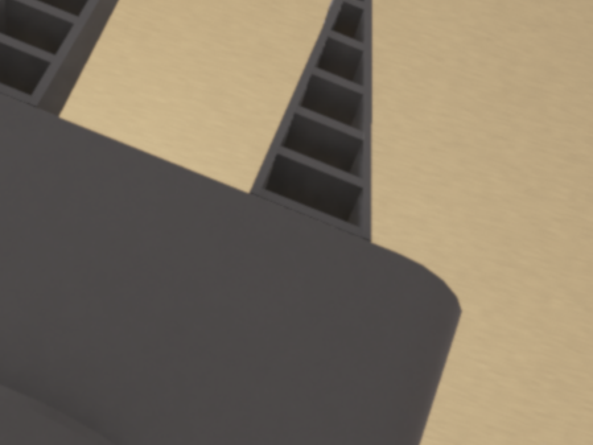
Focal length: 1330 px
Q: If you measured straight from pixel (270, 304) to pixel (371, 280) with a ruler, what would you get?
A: It comes to 23 mm.
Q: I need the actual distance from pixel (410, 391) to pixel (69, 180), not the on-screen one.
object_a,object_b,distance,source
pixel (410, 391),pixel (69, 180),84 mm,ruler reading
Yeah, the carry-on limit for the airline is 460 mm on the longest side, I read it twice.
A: From what you told me, 84 mm.
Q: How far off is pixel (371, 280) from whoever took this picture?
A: That's 284 mm.
